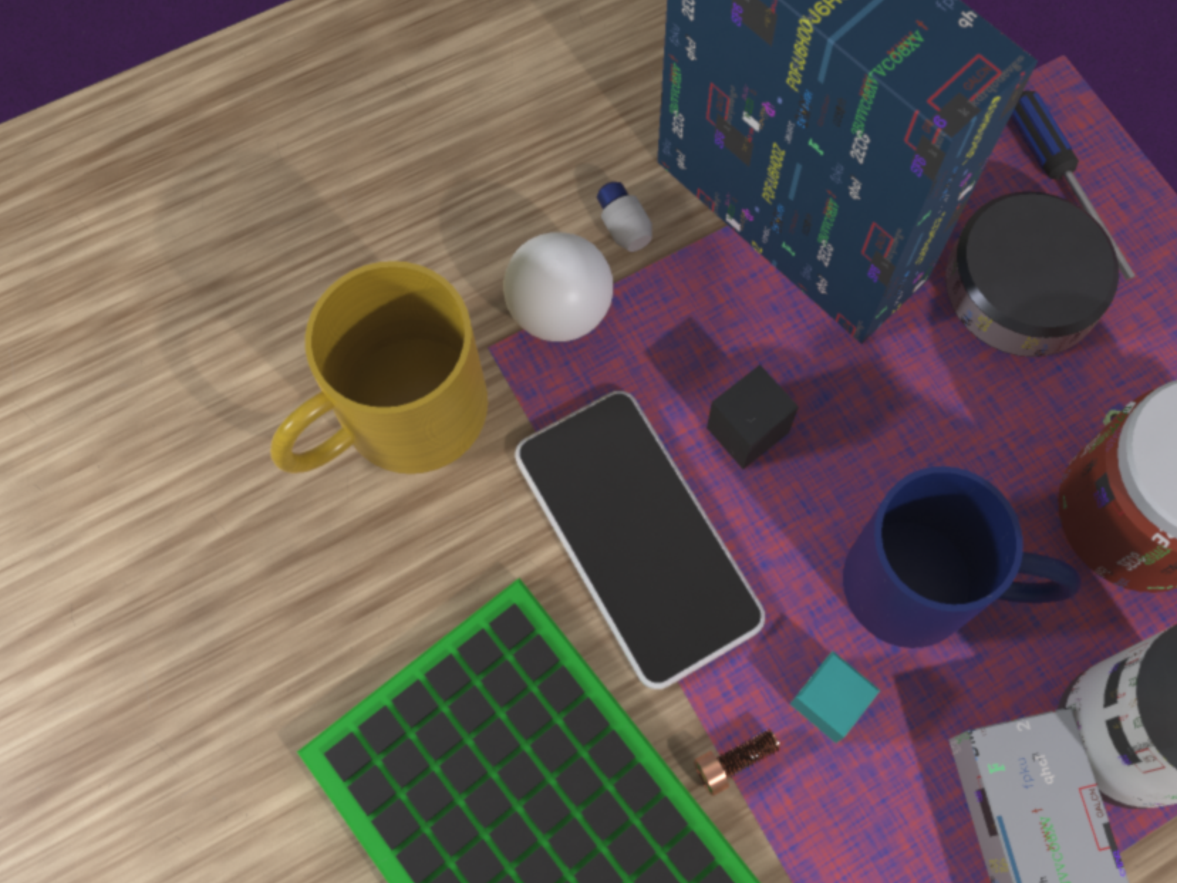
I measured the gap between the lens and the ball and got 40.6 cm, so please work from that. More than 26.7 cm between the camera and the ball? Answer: Yes.
